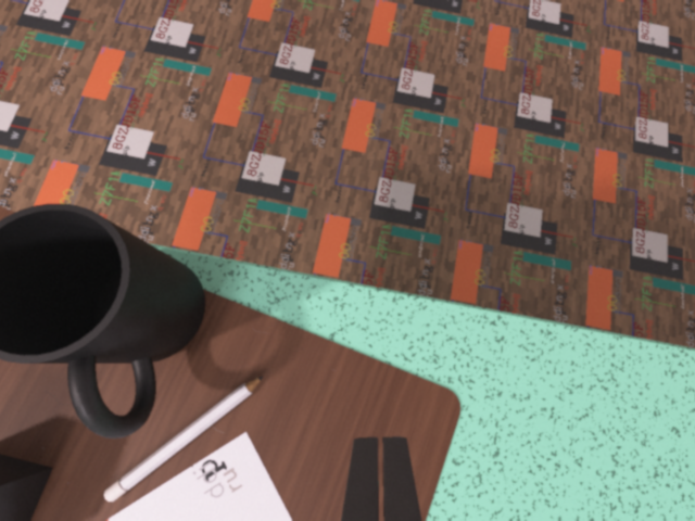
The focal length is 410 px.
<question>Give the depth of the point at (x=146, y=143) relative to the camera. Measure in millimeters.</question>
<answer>The camera depth at the point at (x=146, y=143) is 1117 millimeters.</answer>
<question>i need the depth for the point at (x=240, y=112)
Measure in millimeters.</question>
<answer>The z-distance from the camera to the point at (x=240, y=112) is 1136 millimeters.</answer>
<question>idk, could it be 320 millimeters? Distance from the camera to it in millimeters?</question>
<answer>The camera sees the point at (x=240, y=112) at a depth of 1136 millimeters.</answer>
